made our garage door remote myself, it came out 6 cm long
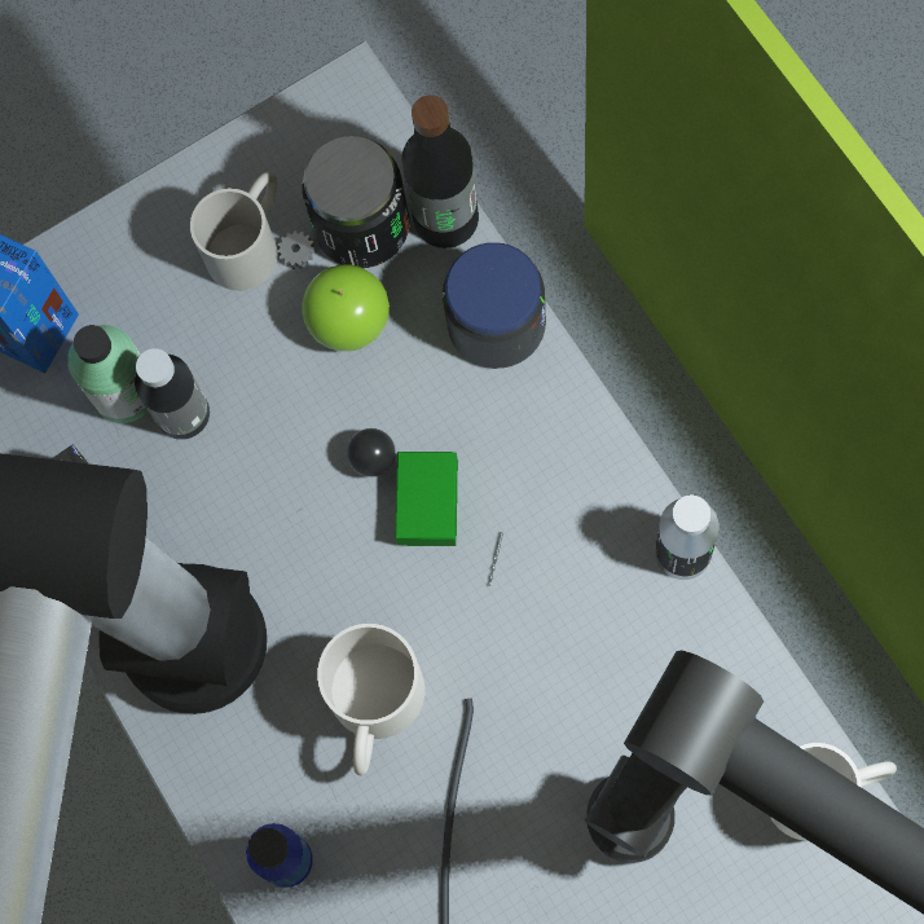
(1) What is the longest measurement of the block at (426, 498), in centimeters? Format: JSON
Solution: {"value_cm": 8}
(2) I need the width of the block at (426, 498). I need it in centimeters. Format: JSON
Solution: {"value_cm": 5}
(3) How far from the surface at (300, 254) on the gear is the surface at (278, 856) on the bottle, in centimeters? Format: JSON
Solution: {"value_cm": 55}
